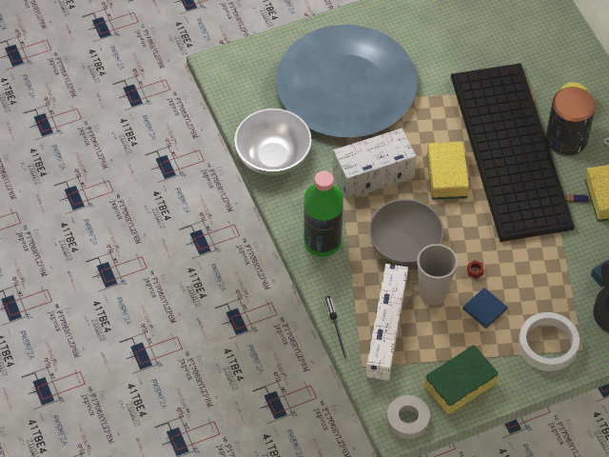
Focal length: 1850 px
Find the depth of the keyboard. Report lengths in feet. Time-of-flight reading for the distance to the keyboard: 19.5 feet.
19.5
